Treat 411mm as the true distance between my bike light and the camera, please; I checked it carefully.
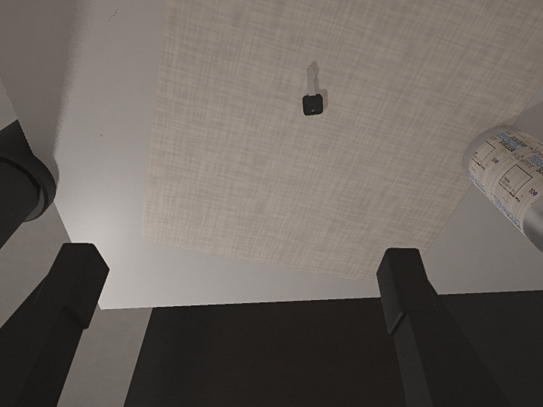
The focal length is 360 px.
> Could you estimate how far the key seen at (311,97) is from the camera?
That's 349mm.
